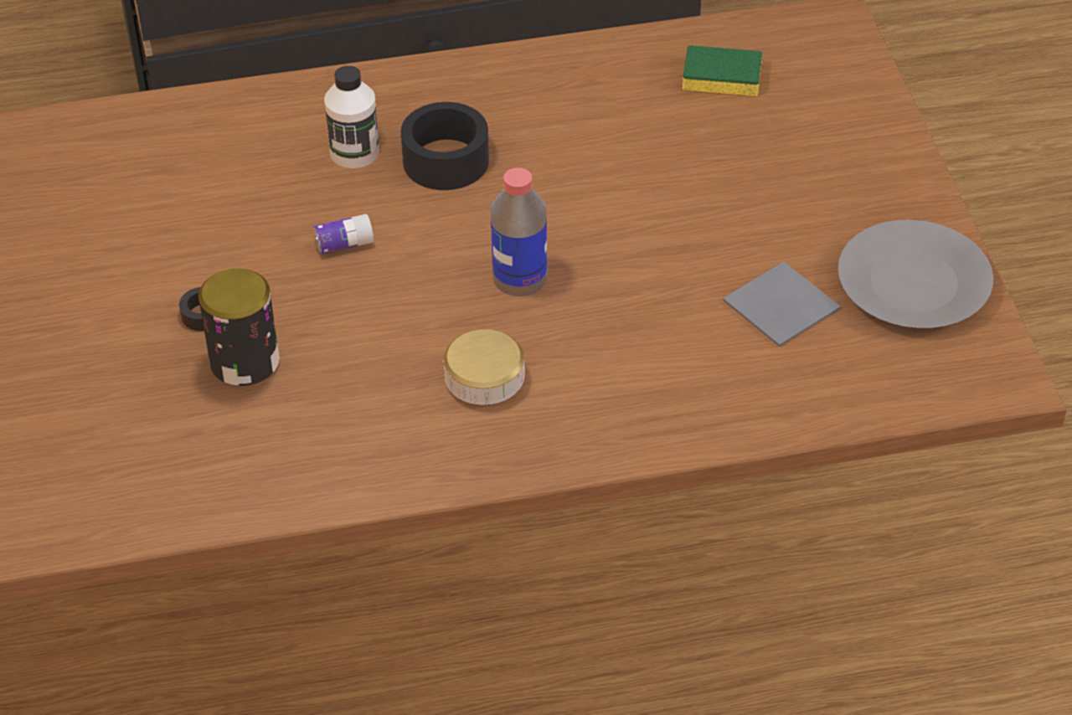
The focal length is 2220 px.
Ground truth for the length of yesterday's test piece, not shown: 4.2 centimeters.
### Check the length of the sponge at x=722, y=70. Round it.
9 centimeters.

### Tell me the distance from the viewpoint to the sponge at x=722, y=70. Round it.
267 centimeters.

